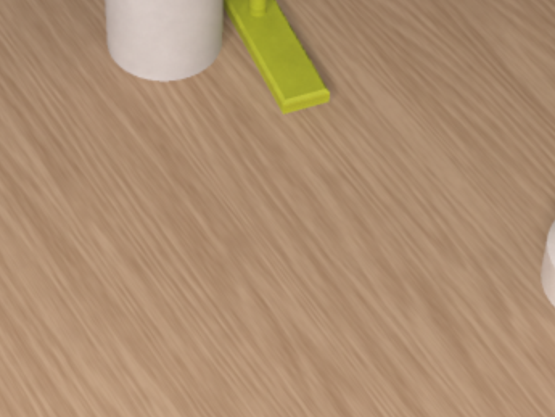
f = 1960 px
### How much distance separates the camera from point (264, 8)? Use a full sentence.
The scene depth at point (264, 8) is 122 cm.

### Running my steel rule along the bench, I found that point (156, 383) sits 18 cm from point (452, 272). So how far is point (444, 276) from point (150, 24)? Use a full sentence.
As the crow flies, point (444, 276) to point (150, 24) is 23 cm.

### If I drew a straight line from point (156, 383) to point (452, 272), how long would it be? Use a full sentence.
The 3D distance between point (156, 383) and point (452, 272) comes to 18 cm.

